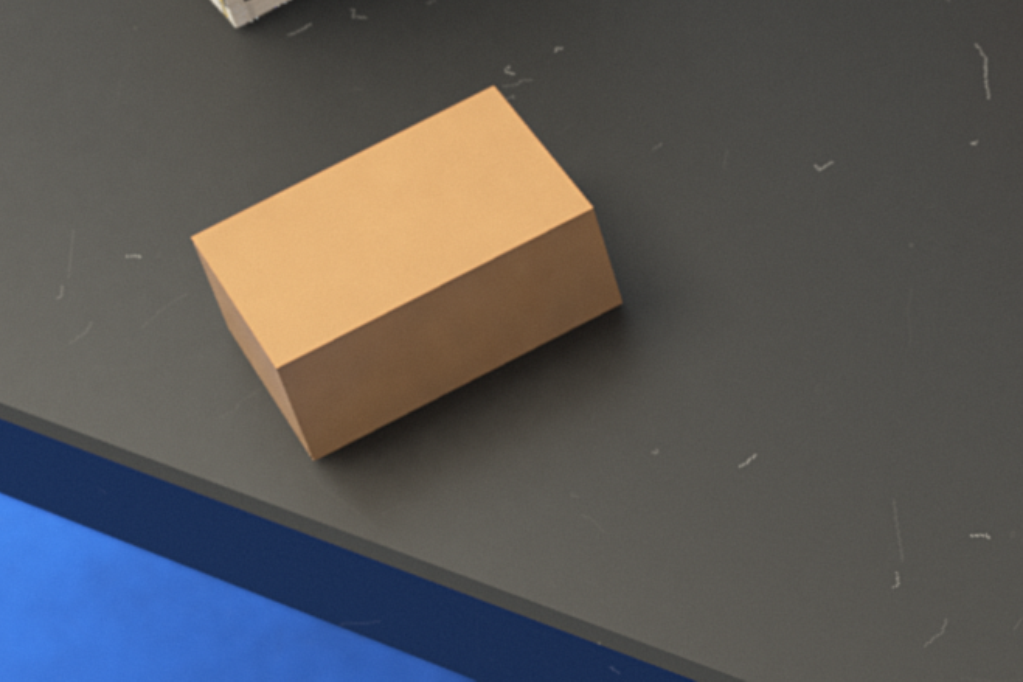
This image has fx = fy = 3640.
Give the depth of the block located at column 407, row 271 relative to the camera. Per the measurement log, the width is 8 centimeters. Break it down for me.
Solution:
True size ≈ 8.0 cm (as stated)
Edges: (246, 352), (573, 184)
Size in pixels = √((573 − 246)² + (352 − 184)²) = 368 px
Depth = focal length × true size ÷ size in pixels = 3640 × 8.0 ÷ 368 = 79.1 cm
